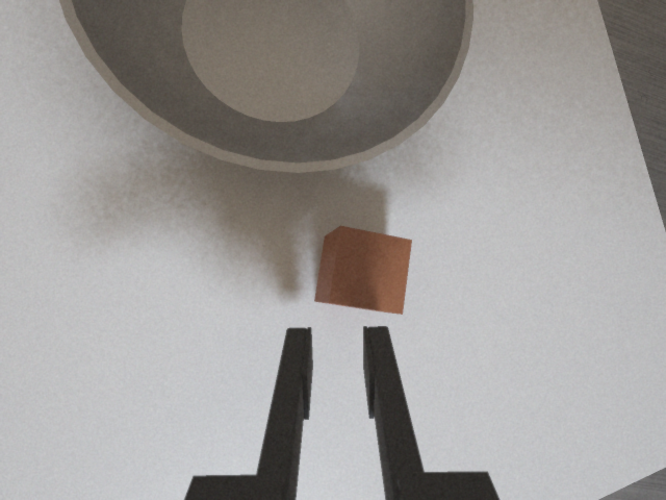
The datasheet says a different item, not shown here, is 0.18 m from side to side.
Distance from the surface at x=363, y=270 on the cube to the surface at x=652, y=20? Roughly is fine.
Estimated: 0.22 m.
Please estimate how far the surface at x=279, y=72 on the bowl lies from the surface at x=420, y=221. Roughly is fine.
That's roughly 0.08 m.
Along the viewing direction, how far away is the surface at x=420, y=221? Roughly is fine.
Somewhere near 0.18 m.
